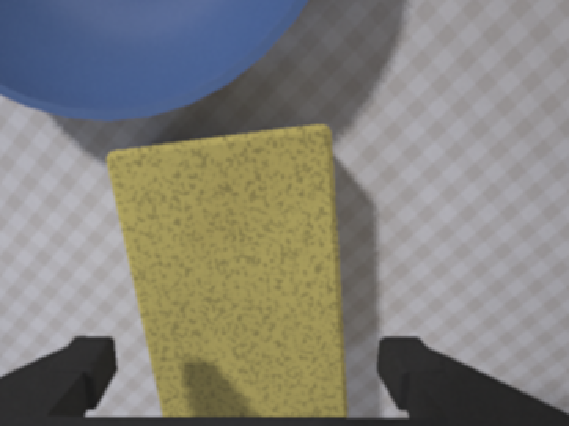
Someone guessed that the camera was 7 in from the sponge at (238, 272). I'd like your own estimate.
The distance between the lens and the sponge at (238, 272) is 4.9 in.
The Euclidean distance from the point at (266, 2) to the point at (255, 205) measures 2.6 in.
